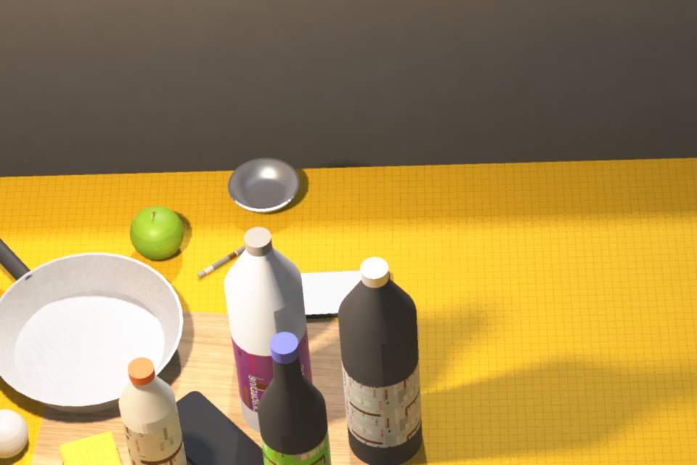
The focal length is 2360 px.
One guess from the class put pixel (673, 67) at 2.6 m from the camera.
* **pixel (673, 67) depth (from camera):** 3.25 m
